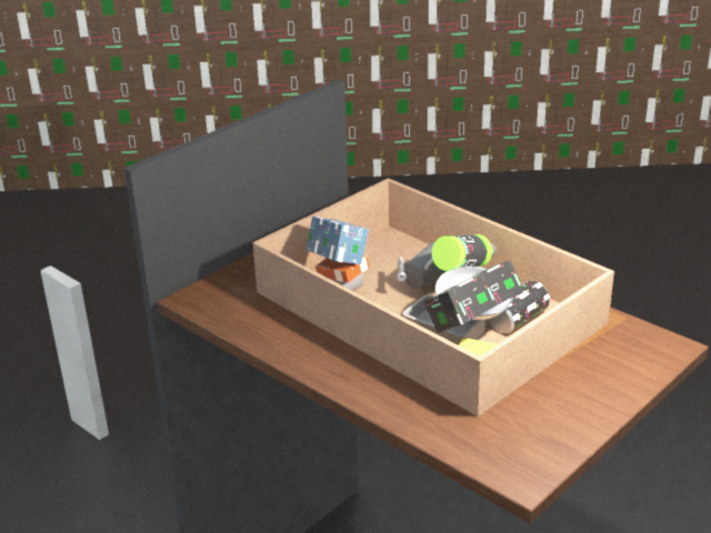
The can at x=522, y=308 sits 2.07 meters from the camera.
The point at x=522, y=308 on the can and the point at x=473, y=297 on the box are 0.19 meters apart.
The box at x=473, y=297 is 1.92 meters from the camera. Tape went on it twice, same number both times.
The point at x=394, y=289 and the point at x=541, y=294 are 0.31 meters apart.
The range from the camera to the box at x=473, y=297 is 1.92 meters.
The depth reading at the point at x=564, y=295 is 2.16 meters.
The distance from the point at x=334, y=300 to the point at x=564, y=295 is 0.47 meters.
